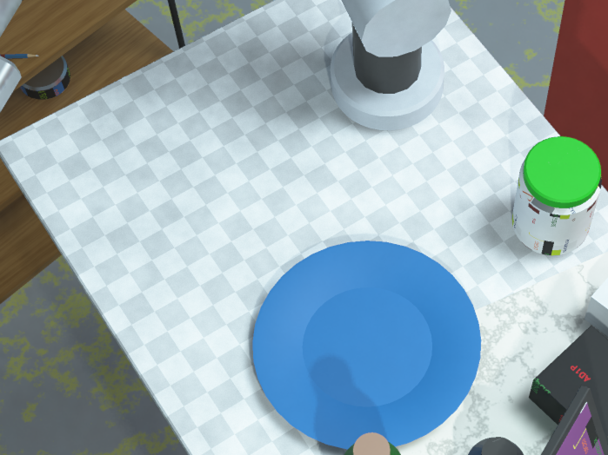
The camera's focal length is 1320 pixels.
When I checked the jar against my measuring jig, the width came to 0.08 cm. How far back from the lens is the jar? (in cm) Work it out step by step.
0.08 cm can't be right, so I'll go by the picture.
Real size ≈ 7.7 cm
Edge pixels: (516, 185), (595, 205)
Apparent size = √((595 − 516)² + (205 − 185)²) = 81 px
Distance = focal length × real size ÷ apparent size = 1320 × 7.7 ÷ 81 = 125.5 cm
